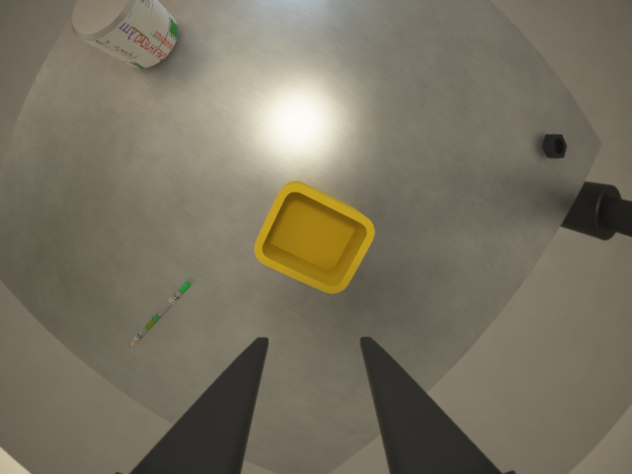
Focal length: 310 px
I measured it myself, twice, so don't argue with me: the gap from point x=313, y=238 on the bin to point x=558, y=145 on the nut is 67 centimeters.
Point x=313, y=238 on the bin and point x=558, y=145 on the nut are 67 centimeters apart.
